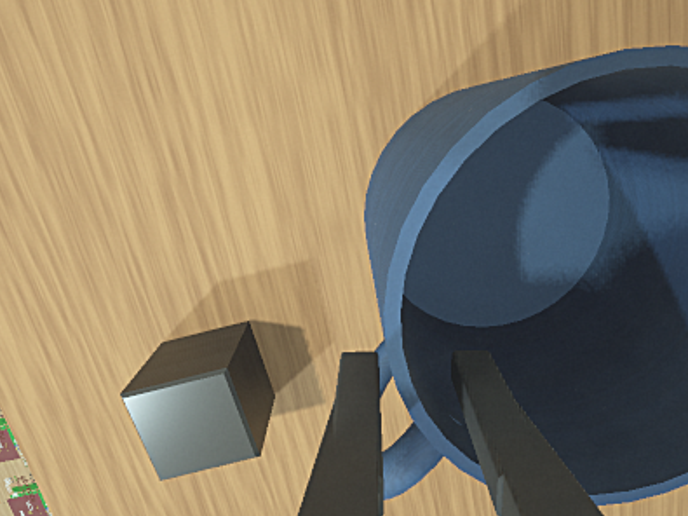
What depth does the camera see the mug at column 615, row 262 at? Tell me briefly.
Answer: Roughly 14.1 centimetres.
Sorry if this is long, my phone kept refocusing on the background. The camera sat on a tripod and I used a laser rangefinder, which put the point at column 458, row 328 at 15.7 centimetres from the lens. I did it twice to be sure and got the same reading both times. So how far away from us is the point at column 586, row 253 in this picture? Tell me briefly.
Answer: 15.2 centimetres from the camera.
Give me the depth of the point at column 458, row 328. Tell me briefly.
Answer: It's 15.7 centimetres away.
